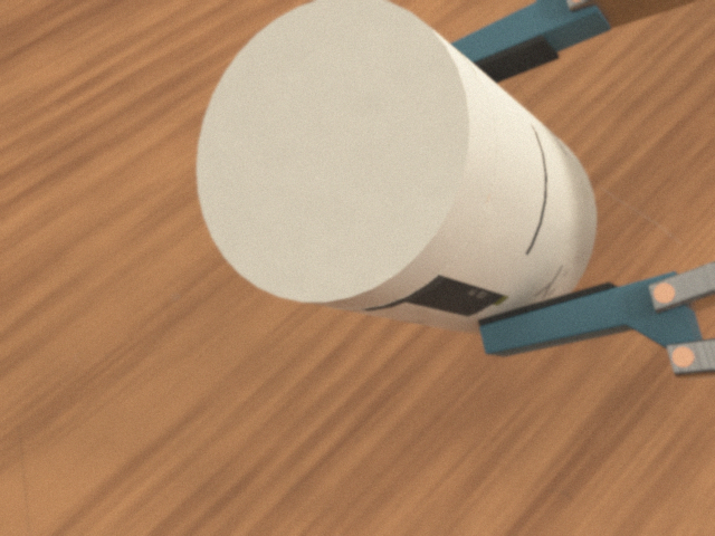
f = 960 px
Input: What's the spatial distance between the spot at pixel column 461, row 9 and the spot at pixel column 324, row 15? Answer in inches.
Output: 15.5 inches
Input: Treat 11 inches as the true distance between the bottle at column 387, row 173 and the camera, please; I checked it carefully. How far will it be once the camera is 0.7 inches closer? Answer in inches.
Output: 10.3 inches
